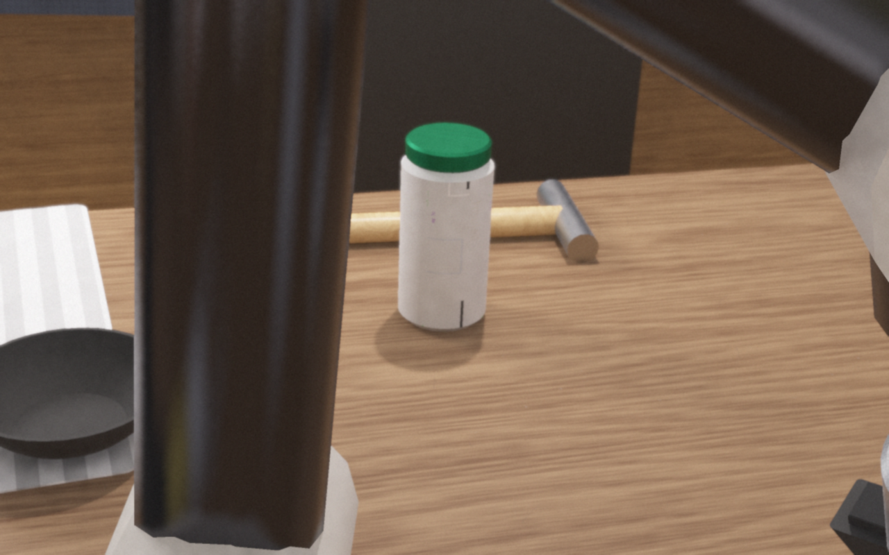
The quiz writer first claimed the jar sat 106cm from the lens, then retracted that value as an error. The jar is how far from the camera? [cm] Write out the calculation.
True size ≈ 6.4 cm
Edges: (400, 225), (490, 228)
Size in the image = √((490 − 400)² + (228 − 225)²) = 90 px
Focal length ≈ 1300 px
Distance from the camera = focal length × true size ÷ size in the image = 1300 × 6.4 ÷ 90 = 92.4 cm
